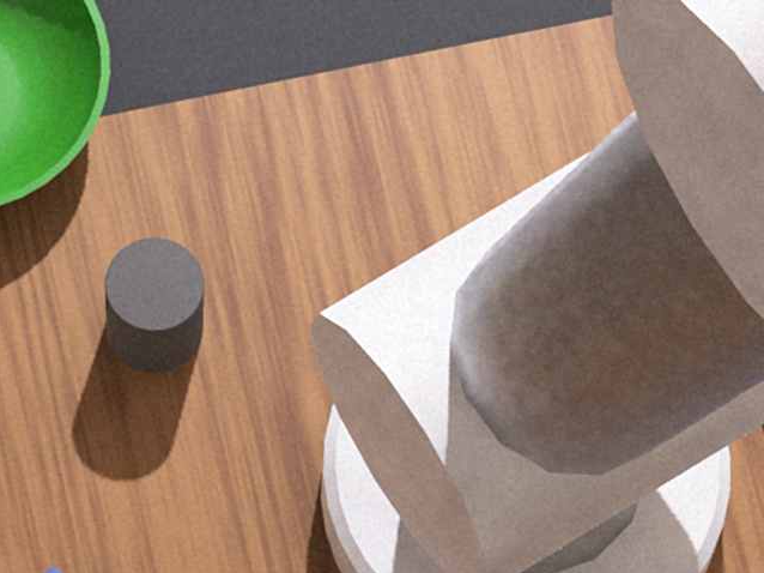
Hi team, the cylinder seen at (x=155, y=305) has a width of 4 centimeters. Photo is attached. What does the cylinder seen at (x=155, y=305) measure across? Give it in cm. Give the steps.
Real size = 4.0 cm, as given
No estimate is needed, so the answer is 4.0 cm.
